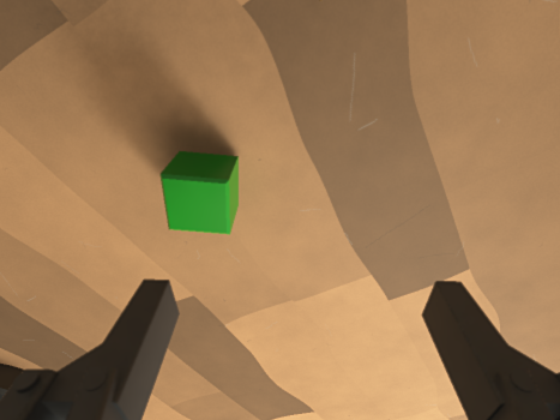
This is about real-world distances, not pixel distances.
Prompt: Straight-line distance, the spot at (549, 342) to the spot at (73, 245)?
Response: 13.2 inches.

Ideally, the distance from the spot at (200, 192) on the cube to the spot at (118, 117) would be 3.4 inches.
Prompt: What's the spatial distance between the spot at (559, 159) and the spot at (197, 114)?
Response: 6.9 inches.

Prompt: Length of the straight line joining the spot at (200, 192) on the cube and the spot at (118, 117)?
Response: 2.2 inches.

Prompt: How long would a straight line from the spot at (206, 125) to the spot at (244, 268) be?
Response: 3.5 inches.

